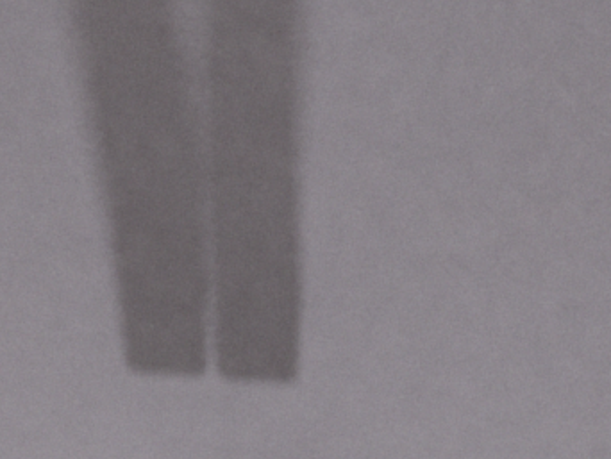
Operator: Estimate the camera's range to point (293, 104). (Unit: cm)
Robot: 9.9
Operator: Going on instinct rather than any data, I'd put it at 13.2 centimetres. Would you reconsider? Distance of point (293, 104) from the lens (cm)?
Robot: 9.9
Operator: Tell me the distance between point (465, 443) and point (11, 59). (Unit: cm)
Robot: 6.7
